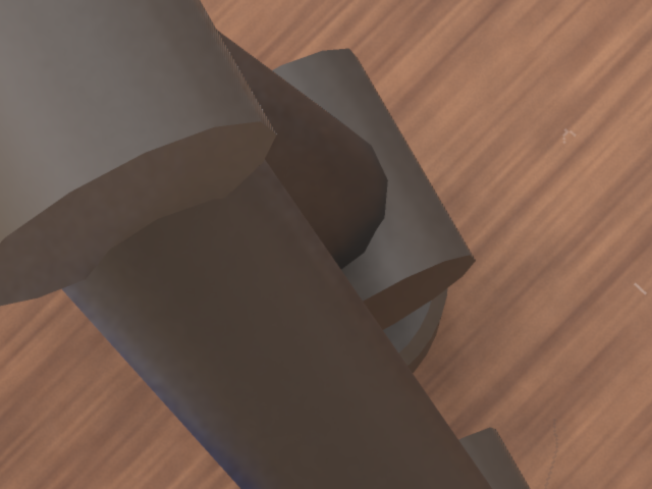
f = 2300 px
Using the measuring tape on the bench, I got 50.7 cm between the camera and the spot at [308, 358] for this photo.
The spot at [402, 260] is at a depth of 65.5 cm.
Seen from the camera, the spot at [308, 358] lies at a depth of 50.7 cm.
